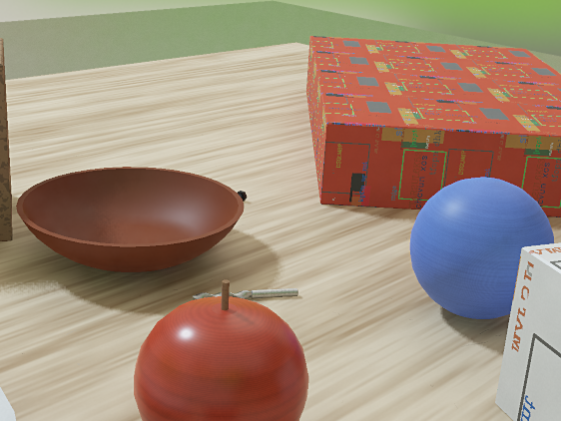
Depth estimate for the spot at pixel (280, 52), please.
Its depth is about 1013 mm.
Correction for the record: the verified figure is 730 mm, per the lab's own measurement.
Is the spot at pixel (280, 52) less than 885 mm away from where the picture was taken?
Yes
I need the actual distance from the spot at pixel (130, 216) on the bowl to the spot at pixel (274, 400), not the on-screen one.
Straight line: 173 mm.
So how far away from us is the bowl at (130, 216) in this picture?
360 mm.
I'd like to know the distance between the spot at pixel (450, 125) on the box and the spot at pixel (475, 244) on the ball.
It comes to 128 mm.
